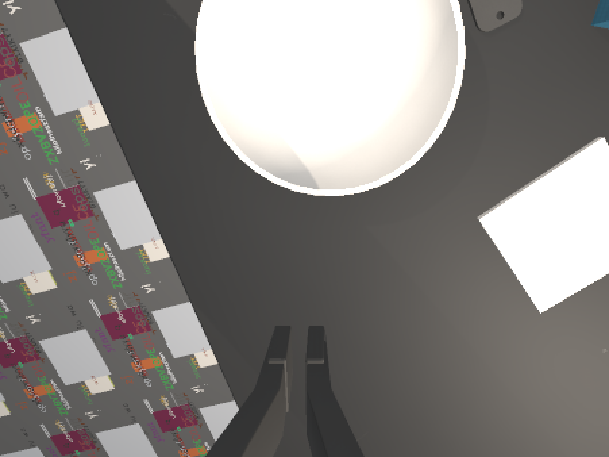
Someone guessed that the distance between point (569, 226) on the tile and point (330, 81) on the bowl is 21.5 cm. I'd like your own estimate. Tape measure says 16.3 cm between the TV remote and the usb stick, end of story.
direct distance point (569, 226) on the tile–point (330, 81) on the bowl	16.4 cm.
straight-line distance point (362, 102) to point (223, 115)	7.4 cm.
